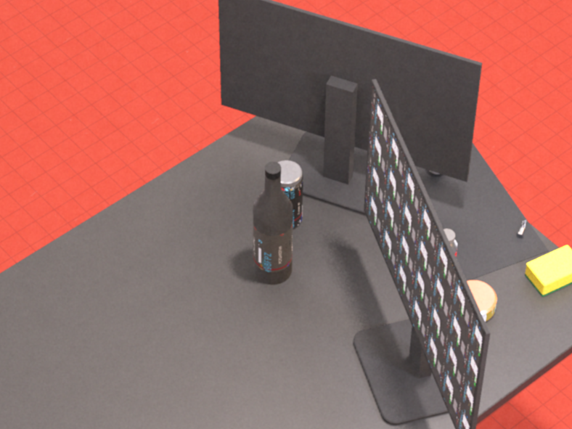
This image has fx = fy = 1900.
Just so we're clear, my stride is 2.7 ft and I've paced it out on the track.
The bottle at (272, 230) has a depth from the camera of 11.7 ft.
